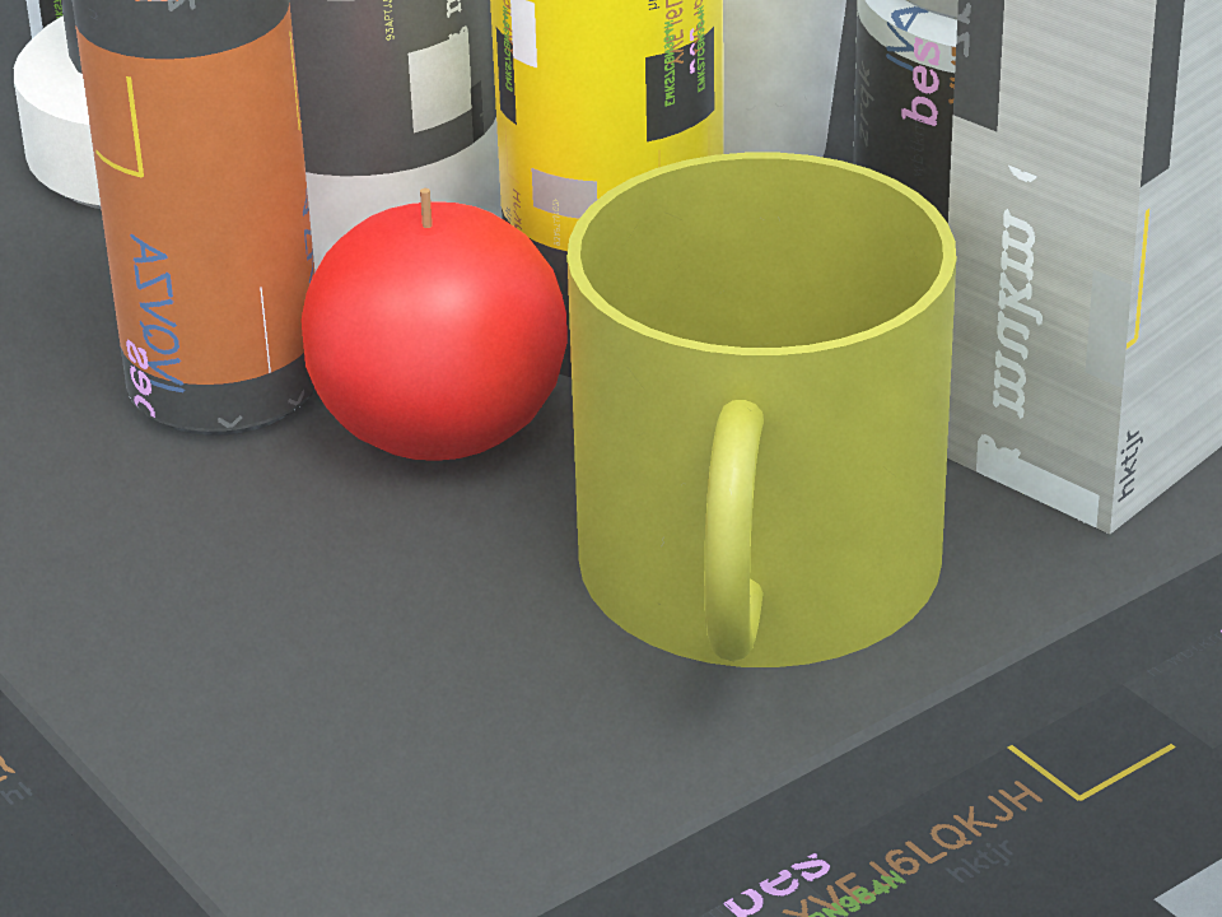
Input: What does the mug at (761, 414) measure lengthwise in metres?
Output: around 0.125 metres
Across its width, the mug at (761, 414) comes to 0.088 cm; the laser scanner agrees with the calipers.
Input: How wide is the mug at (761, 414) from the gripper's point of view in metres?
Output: About 0.088 metres, going by the photo. Is 0.088 cm a typo?
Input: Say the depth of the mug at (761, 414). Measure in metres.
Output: around 0.679 metres
